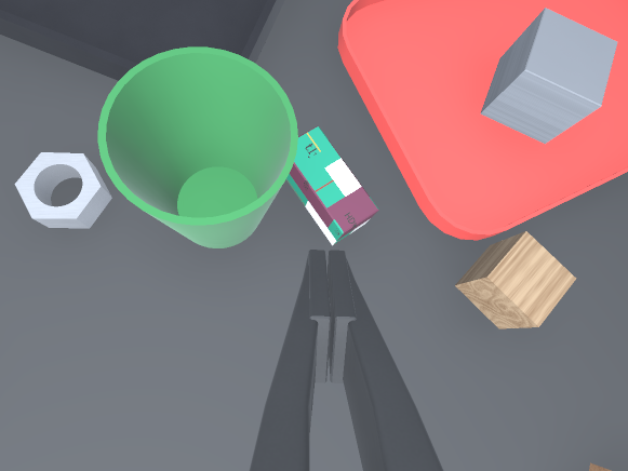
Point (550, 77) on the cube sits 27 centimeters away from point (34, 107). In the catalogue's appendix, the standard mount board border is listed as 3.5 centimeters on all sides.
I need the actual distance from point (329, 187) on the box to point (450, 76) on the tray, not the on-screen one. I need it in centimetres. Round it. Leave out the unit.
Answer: 12
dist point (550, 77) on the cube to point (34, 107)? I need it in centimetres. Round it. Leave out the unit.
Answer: 27
